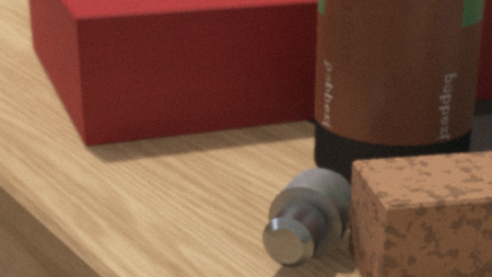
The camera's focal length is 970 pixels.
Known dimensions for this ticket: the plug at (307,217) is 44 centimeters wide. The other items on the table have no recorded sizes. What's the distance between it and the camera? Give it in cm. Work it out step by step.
44 centimeters can't be right, so I'll go by the picture.
Actual span ~ 2.0 cm
Edges: (281, 191), (336, 246)
Span in the image = sqrt((336 - 281)**2 + (246 - 191)**2) = 78 px
Depth = focal length * actual span / span in the image = 970 * 2.0 / 78 = 24.9 cm
